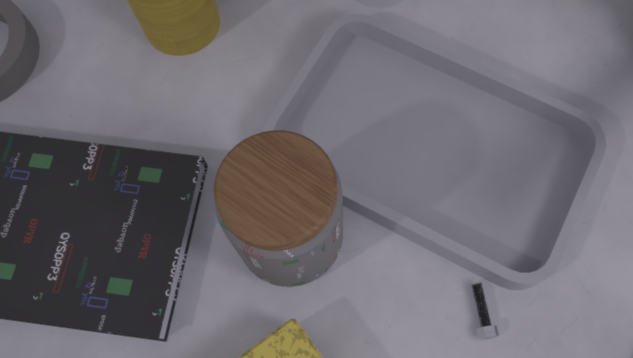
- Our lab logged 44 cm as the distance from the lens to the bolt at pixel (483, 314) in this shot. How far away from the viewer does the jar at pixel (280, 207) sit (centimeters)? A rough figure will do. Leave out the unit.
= 36
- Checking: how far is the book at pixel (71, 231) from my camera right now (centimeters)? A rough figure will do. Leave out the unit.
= 47
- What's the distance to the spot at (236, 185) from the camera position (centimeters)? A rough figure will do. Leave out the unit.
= 37
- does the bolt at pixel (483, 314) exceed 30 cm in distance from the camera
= Yes.
